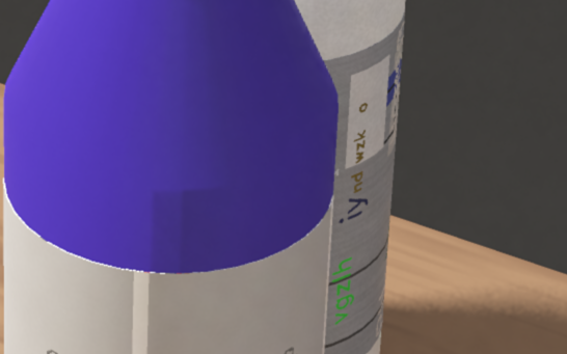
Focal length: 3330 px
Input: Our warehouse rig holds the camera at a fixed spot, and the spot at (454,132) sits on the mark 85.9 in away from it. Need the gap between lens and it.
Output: 85.9 in
